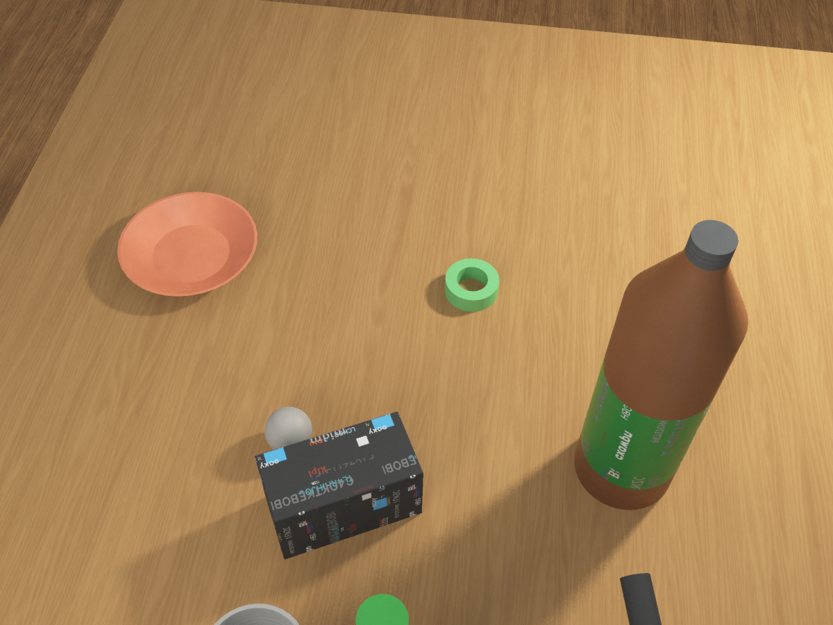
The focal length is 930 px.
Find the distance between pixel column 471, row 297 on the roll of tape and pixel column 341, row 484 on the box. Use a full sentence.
Measured point to point, pixel column 471, row 297 on the roll of tape and pixel column 341, row 484 on the box are 26.9 cm apart.
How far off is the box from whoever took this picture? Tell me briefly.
The box sits 74.5 cm from the camera.
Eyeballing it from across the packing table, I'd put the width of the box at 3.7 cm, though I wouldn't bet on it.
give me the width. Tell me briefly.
Measured across, the box comes to 12.5 cm.
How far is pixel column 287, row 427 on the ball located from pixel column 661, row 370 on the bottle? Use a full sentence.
The Euclidean distance from pixel column 287, row 427 on the ball to pixel column 661, row 370 on the bottle measures 33.6 cm.
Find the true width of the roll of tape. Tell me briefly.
In reality, the roll of tape is 5.4 cm wide.
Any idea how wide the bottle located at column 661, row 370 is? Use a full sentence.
For the bottle located at column 661, row 370, the width is 8.5 cm.
